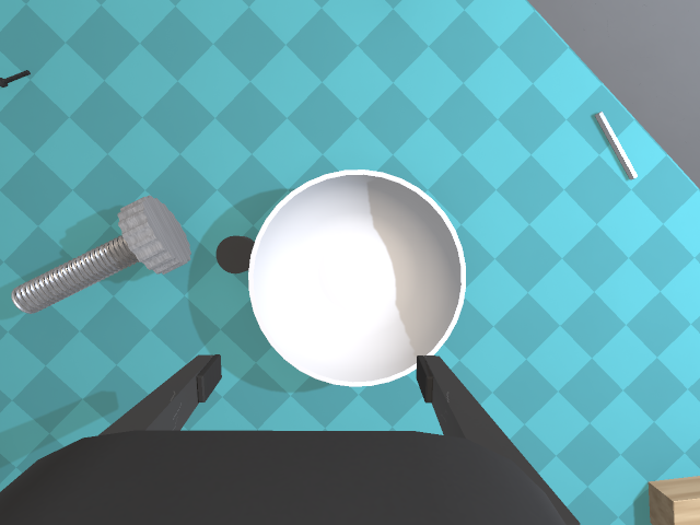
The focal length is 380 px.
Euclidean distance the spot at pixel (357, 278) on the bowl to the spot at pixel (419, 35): 174 millimeters
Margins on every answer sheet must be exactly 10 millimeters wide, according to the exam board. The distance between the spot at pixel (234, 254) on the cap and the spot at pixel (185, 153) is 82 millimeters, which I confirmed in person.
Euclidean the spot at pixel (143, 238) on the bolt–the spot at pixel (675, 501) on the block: 403 millimeters
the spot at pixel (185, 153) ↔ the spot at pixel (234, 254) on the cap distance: 82 millimeters
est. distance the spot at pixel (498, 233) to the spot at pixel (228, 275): 199 millimeters
